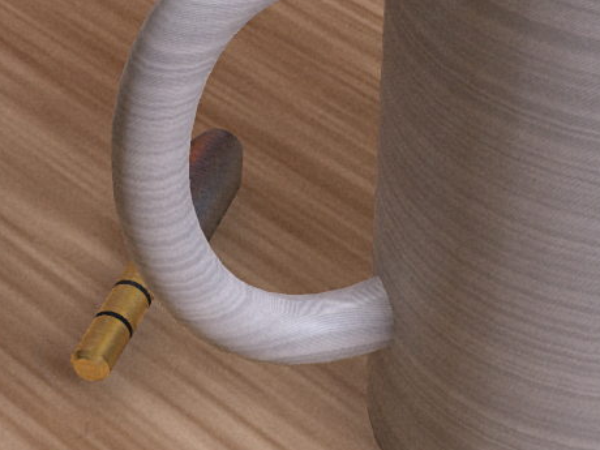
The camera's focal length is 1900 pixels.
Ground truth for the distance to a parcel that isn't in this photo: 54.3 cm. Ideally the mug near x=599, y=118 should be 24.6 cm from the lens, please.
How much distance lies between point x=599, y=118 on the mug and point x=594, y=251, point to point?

roughly 1.9 cm

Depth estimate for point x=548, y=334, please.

roughly 23.7 cm

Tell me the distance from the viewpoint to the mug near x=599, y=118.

roughly 21.4 cm

